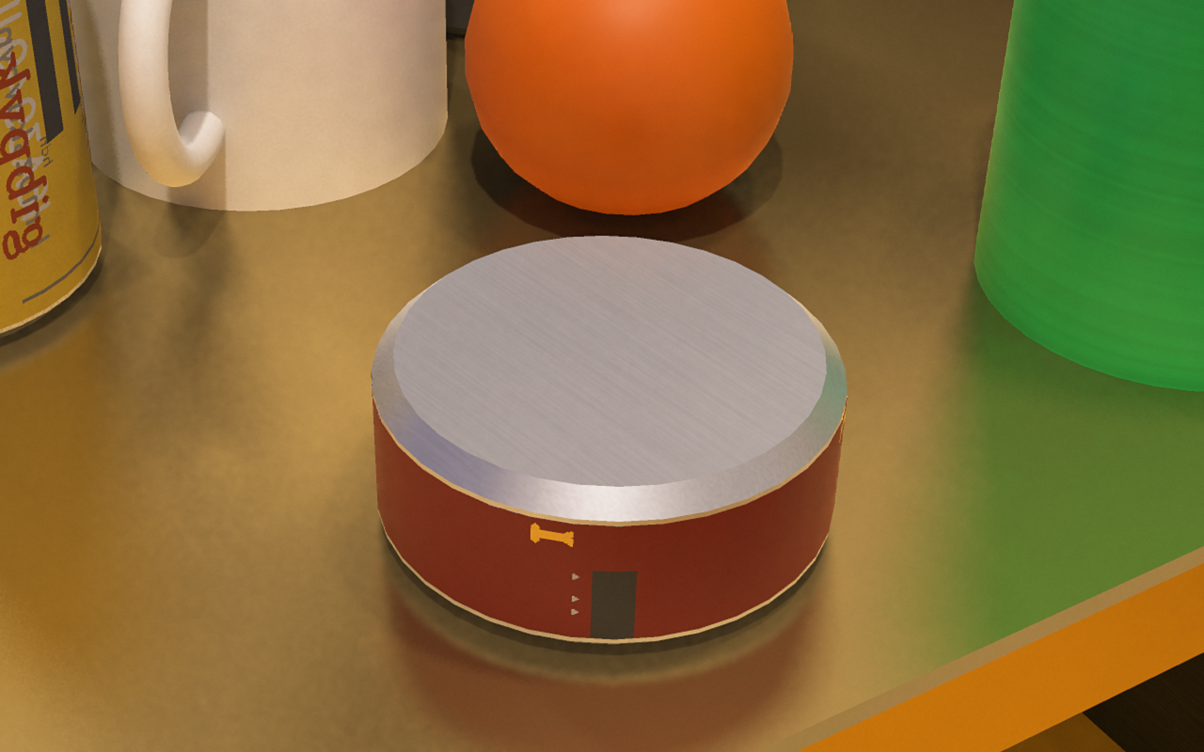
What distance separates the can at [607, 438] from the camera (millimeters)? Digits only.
344

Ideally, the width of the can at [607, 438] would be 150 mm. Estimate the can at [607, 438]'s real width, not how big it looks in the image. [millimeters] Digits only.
81

